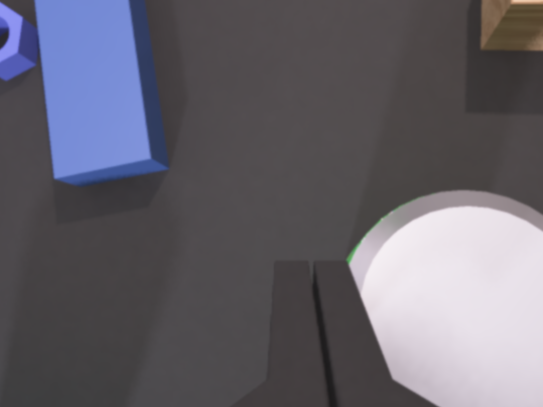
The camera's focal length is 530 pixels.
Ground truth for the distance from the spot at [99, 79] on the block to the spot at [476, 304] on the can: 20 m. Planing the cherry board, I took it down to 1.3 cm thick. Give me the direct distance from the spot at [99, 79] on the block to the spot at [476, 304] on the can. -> About 20 cm, going by the photo. Is 20 m a typo?
